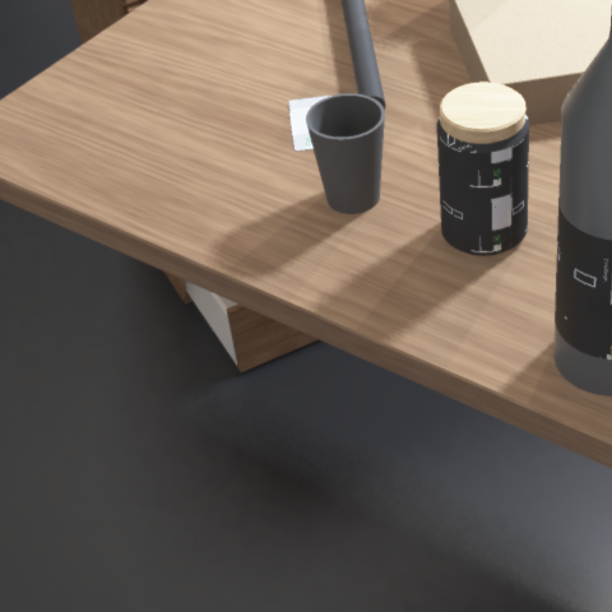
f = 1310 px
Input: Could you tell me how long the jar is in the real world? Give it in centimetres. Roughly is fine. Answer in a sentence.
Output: Along its longest axis, the jar measures 15 cm.
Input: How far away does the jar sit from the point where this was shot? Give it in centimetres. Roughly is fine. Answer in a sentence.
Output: The jar sits 106 cm from the camera.
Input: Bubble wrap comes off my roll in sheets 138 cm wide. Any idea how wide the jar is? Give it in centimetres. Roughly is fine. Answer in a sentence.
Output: Edge to edge, the jar spans 7 cm.
